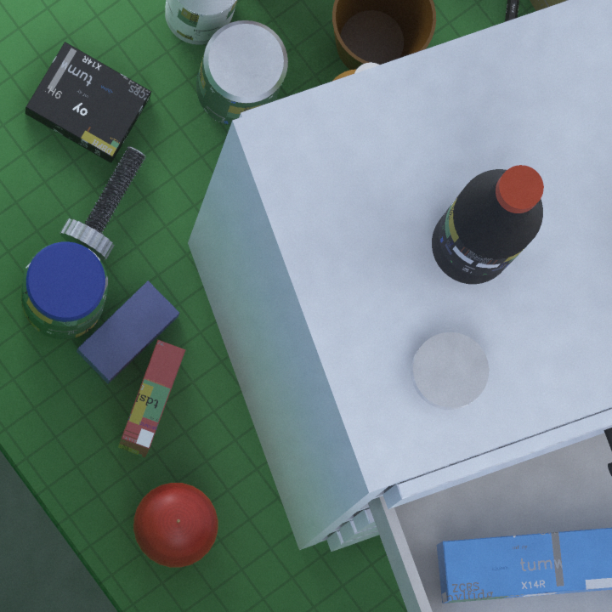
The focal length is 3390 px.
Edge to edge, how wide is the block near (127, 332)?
about 0.04 m

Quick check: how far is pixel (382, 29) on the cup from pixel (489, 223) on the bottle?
about 0.77 m

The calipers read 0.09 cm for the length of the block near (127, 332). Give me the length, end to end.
That 0.09 cm doesn't fit this picture. I'd estimate 0.09 m.

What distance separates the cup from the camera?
about 3.08 m

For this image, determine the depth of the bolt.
about 3.01 m

